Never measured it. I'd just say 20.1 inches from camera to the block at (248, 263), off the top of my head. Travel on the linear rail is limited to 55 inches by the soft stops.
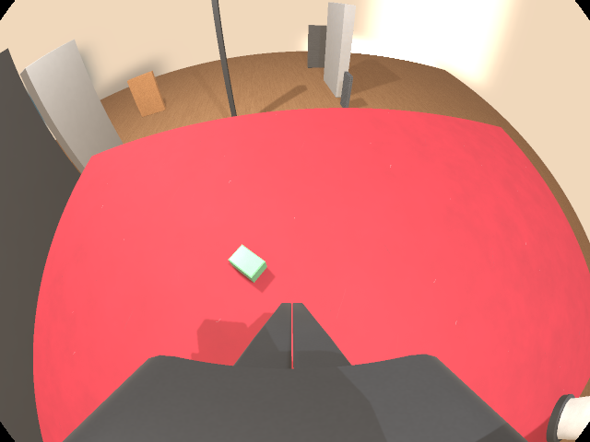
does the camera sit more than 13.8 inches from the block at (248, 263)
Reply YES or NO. NO
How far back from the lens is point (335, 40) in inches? approx. 70.5 inches
